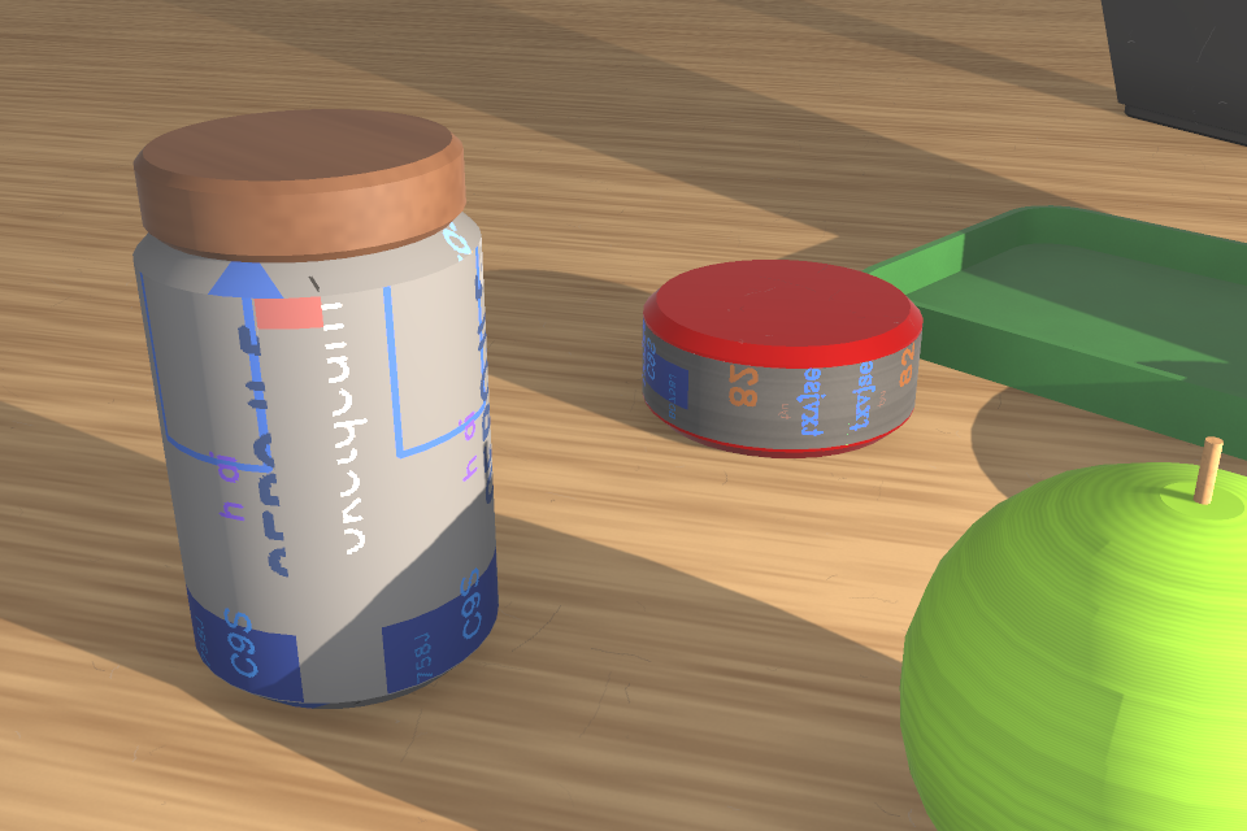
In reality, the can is 8.1 cm wide.
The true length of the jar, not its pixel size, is 12.4 cm.
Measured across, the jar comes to 6.5 cm.
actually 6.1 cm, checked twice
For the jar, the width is 6.1 cm.
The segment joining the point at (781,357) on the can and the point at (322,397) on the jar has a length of 15.2 cm.
